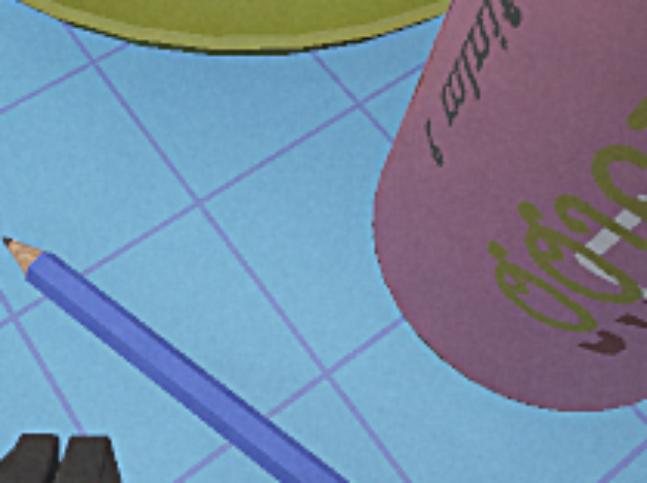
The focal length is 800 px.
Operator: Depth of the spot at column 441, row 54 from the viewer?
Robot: 4.8in
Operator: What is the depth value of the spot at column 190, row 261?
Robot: 6.7in
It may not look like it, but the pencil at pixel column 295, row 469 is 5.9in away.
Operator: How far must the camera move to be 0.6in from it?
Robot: 5.3in
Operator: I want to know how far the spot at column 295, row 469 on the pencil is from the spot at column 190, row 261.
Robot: 1.9in
